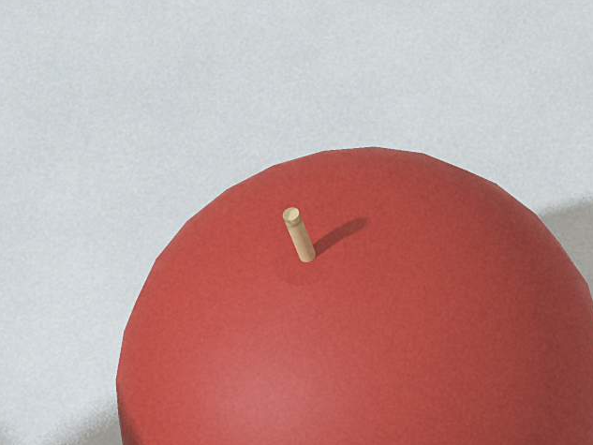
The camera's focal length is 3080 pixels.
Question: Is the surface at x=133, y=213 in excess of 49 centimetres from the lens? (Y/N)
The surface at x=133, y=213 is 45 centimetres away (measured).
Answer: N

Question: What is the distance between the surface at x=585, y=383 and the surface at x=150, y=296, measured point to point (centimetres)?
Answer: 5.4 centimetres

